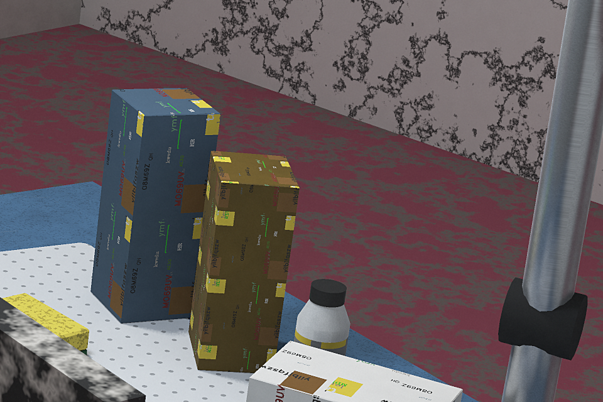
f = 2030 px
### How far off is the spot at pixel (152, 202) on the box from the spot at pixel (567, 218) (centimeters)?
43 cm

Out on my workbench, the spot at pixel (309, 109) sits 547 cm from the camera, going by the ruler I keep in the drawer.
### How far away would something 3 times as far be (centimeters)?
1641 cm

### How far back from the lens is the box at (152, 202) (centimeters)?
179 cm

